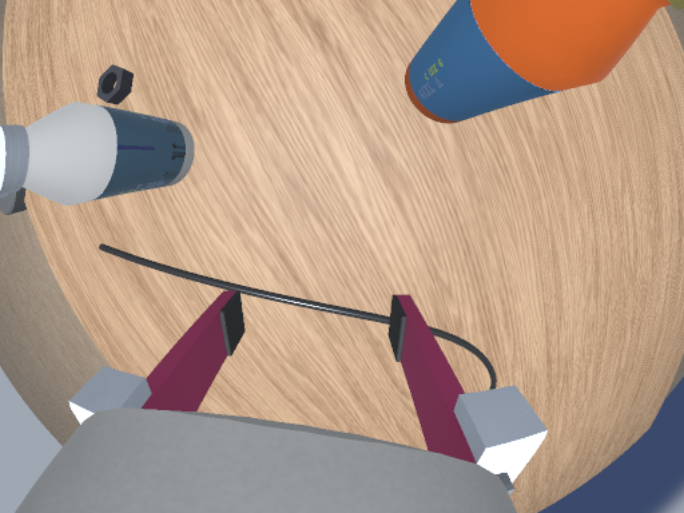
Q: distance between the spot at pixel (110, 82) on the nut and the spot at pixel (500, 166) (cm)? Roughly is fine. 36 centimeters
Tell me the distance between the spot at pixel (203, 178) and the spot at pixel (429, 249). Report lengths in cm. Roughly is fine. 19 centimeters
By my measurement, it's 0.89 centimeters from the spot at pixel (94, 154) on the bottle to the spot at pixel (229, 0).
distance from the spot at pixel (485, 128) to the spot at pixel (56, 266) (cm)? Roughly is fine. 48 centimeters
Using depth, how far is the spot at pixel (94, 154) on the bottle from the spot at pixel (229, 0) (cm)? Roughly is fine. Roughly 18 centimeters. The 0.89 centimeters figure must have the wrong number or unit.
